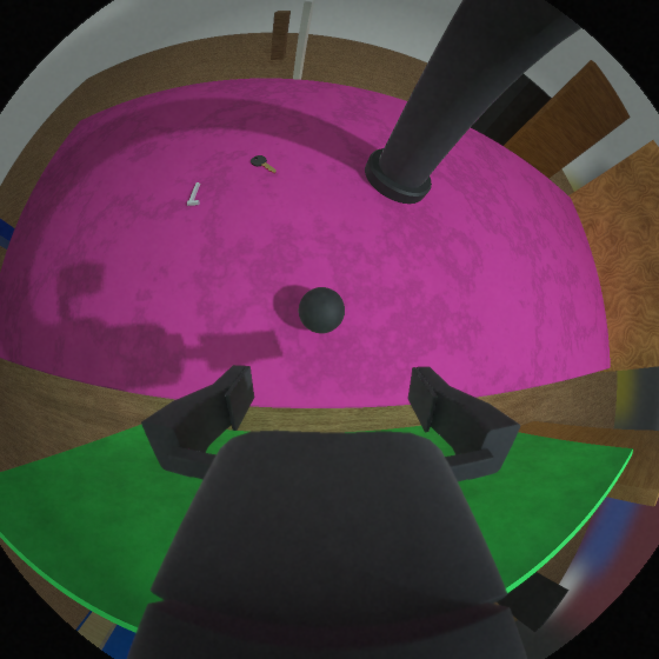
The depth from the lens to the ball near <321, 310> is 18.9 cm.
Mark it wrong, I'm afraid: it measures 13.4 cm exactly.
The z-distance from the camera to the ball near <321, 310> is 13.4 cm.
